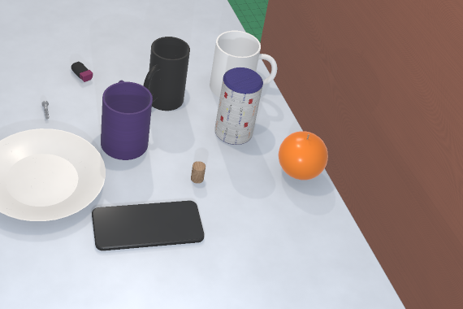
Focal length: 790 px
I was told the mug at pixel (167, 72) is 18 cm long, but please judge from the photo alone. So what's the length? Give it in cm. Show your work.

Distance ≈ 138.1 cm
Endpoints: (161, 110), (170, 36)
Span in the image = √((170 − 161)² + (110 − 36)²) = 75 px
True span = distance × span in the image / focal length = 138.1 × 75 / 790 = 13.1 cm
